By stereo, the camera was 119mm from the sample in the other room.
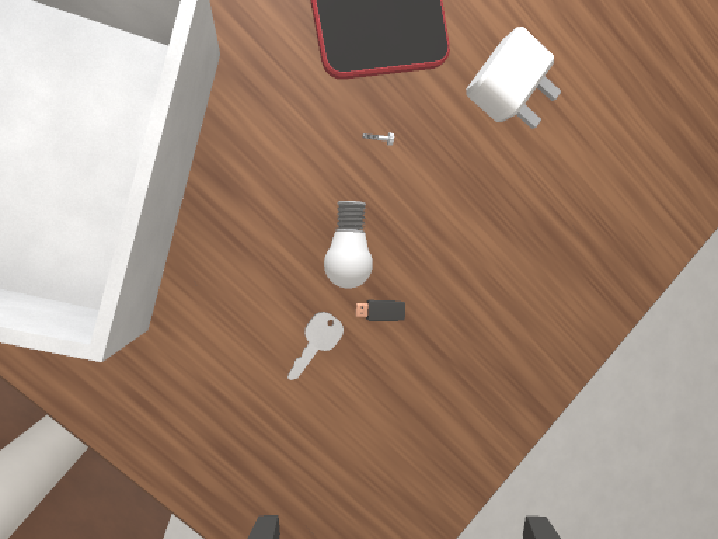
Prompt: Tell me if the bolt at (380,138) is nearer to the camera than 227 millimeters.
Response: No.

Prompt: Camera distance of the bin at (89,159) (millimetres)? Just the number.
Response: 251

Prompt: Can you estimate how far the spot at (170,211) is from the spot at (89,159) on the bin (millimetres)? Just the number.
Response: 56

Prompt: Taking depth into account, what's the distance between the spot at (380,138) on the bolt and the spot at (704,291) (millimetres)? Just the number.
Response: 1580

